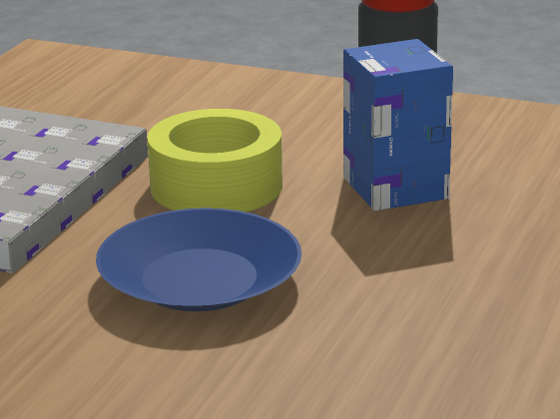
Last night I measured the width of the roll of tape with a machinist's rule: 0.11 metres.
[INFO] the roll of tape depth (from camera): 1.22 metres
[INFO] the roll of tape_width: 0.11 metres
